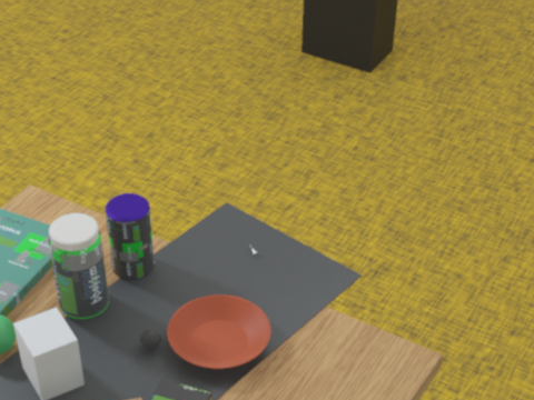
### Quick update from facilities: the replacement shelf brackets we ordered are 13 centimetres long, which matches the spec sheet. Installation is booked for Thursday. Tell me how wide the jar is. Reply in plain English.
Somewhere near 7 centimetres.

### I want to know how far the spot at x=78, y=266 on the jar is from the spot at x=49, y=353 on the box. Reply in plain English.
Estimated: 15 centimetres.

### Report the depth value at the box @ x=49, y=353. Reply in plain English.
139 centimetres, roughly.

